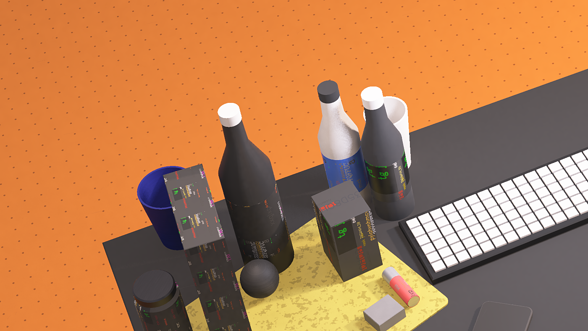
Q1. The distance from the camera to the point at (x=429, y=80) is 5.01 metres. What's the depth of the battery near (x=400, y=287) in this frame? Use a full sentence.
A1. The battery near (x=400, y=287) has a depth from the camera of 3.56 metres.

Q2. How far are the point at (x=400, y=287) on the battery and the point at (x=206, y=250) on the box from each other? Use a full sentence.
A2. A straight line from the point at (x=400, y=287) on the battery to the point at (x=206, y=250) on the box would be 0.36 metres long.

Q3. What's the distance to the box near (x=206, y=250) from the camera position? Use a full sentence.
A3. The distance between the lens and the box near (x=206, y=250) is 3.41 metres.

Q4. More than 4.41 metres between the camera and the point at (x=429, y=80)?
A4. yes

